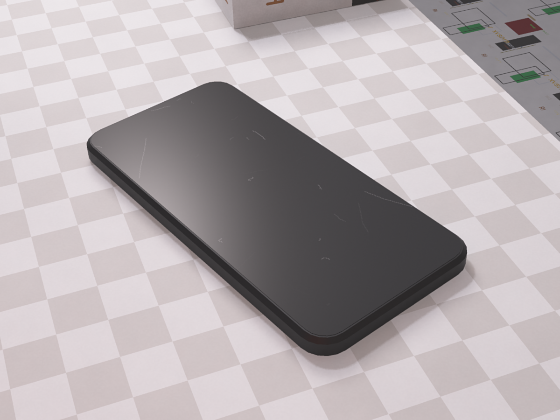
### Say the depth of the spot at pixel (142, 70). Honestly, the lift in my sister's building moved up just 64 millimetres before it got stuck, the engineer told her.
400 millimetres

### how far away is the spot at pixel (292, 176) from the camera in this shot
326 millimetres

